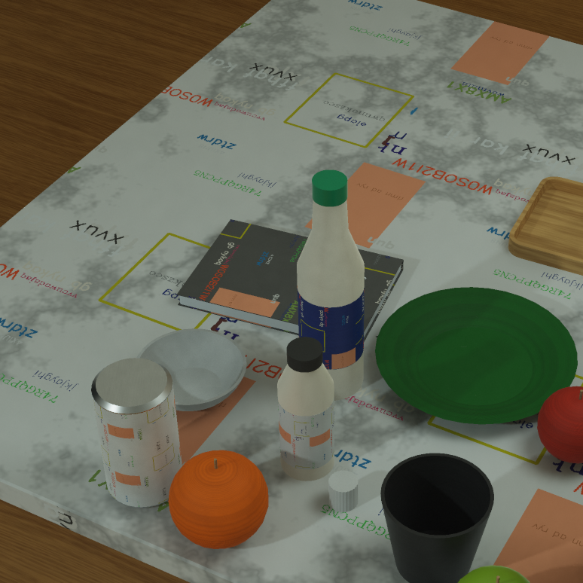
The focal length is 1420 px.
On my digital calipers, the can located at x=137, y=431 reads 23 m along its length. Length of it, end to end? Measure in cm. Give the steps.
23 m can't be right, so I'll go by the picture.
Depth ≈ 120.1 cm
Edge pixels: (127, 358), (151, 506)
Apparent span = sqrt((151 - 127)^2 + (506 - 358)^2) = 150 px
True span = depth * apparent span / focal length = 120.1 * 150 / 1420 = 12.7 cm
